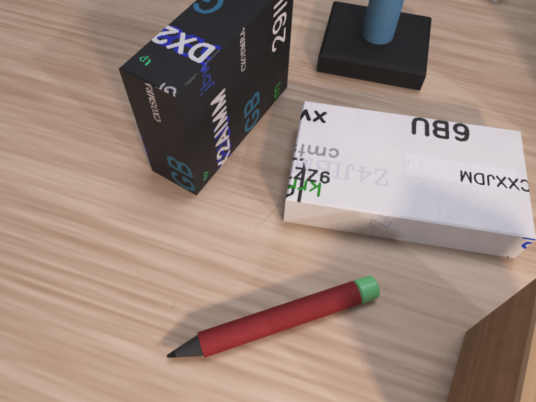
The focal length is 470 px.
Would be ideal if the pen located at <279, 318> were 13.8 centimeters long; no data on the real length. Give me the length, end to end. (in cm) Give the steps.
Depth ≈ 19.2 cm
Opposite edges: (167, 356), (378, 285)
Size in pixels = √((378 - 167)² + (356 - 285)²) = 223 px
True size = depth · size in pixels / focal length = 19.2 · 223 / 470 = 9.1 cm
